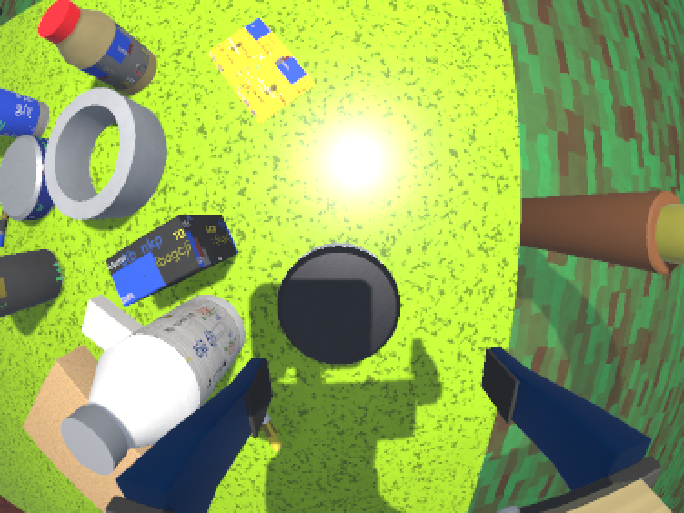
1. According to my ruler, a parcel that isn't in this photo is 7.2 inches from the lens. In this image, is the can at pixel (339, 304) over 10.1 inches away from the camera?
no
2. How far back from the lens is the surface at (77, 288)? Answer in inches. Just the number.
10
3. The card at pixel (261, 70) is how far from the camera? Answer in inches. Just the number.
9.1
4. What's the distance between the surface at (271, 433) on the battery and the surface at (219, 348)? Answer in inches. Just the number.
4.5
